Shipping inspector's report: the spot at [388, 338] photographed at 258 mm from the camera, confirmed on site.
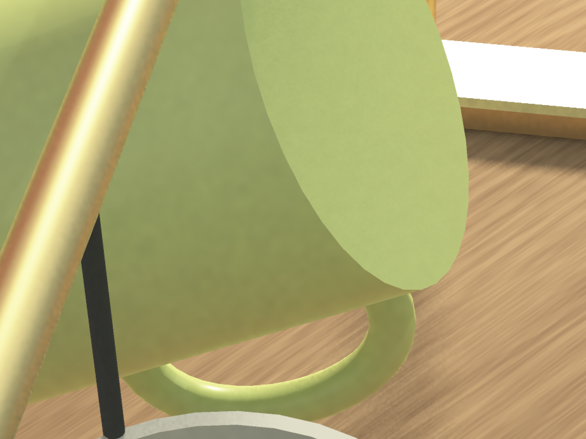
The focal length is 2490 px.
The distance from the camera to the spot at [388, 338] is 258 mm.
